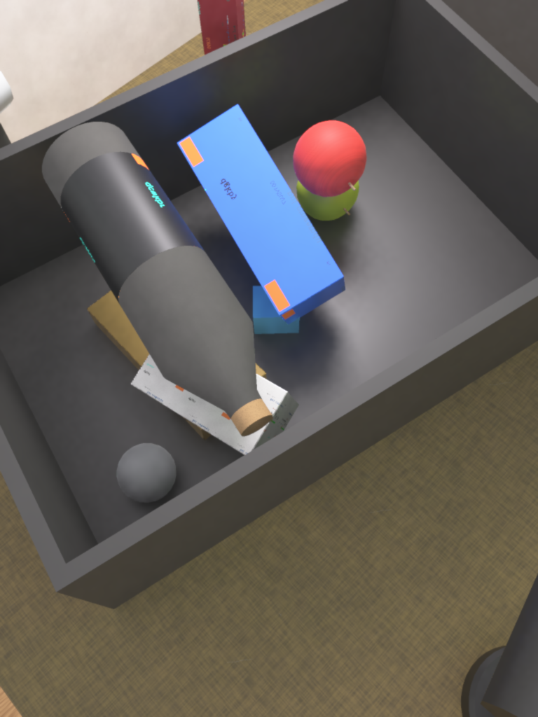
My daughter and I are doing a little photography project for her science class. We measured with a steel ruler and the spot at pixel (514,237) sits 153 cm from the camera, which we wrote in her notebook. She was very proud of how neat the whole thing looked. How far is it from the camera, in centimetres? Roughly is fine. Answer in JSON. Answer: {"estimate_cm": 153}
